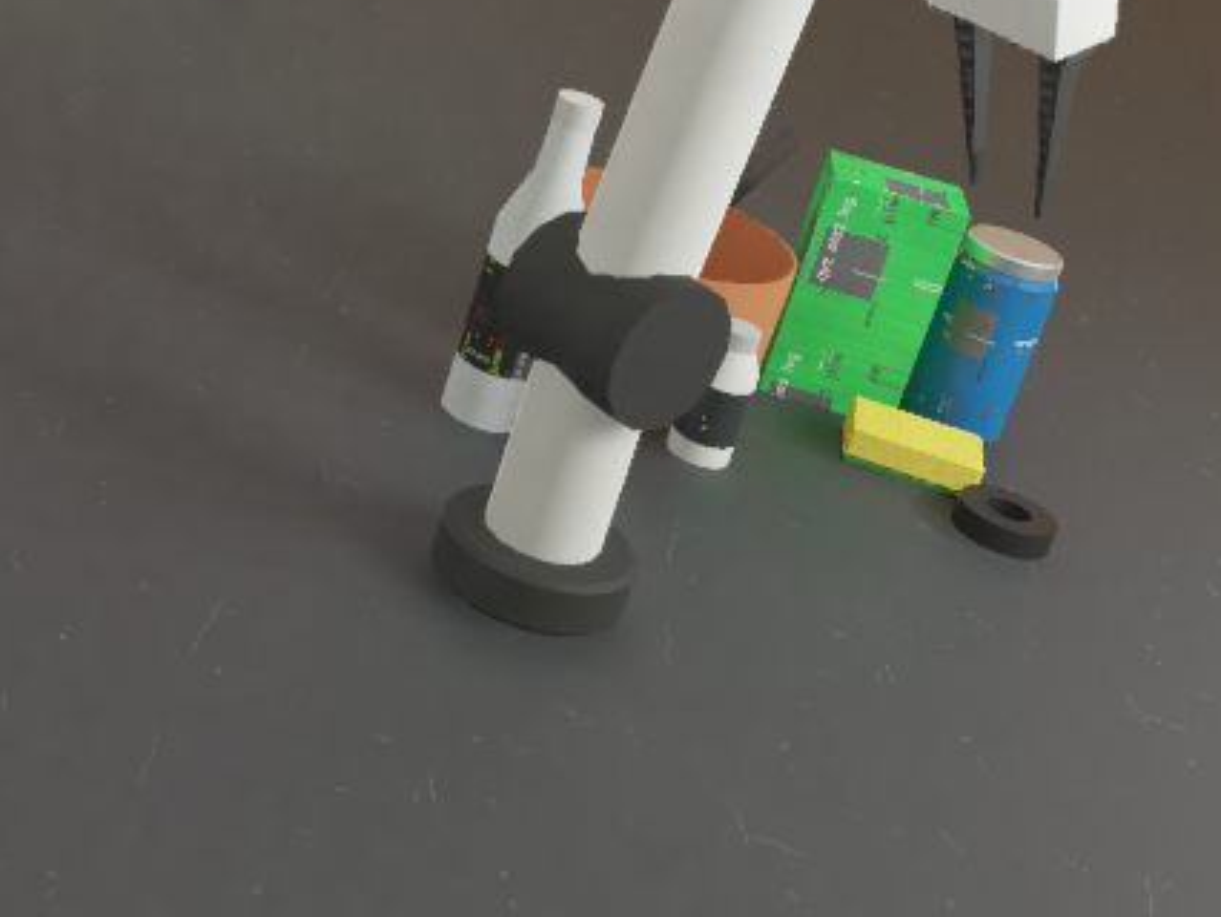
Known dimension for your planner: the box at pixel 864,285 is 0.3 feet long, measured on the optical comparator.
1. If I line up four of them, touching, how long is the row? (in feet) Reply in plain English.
That would be 1.2 feet.
